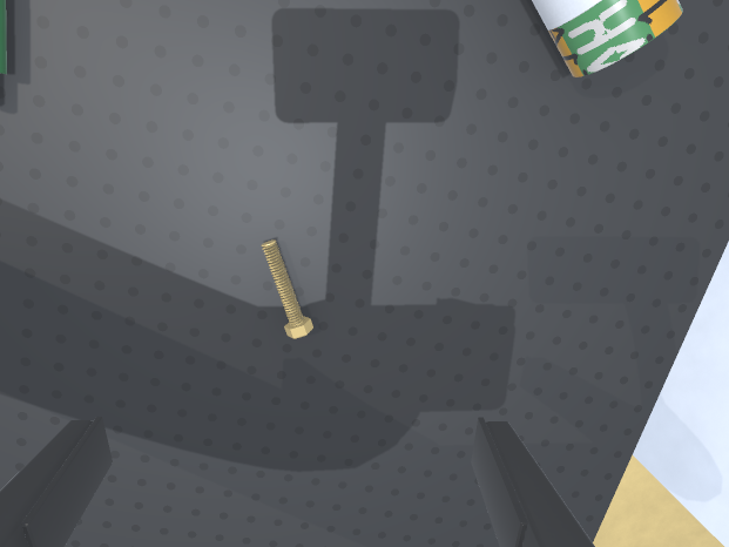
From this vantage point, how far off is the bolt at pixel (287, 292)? 0.174m
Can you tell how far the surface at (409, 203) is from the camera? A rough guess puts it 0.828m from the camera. 0.177m
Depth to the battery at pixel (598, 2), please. 0.136m
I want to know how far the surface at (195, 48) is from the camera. 0.153m
